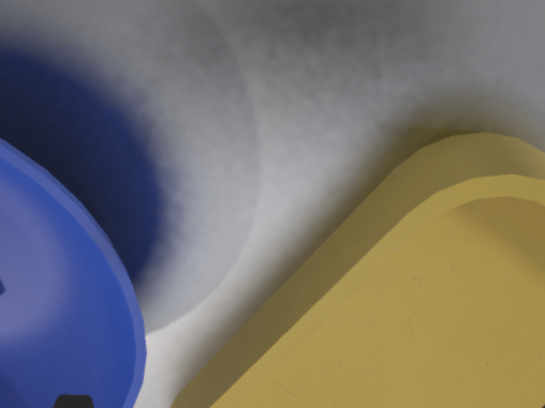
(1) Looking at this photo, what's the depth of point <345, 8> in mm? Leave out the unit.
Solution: 154
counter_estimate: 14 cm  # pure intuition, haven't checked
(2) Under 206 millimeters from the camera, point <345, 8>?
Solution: Yes
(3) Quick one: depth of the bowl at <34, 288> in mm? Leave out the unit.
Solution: 201
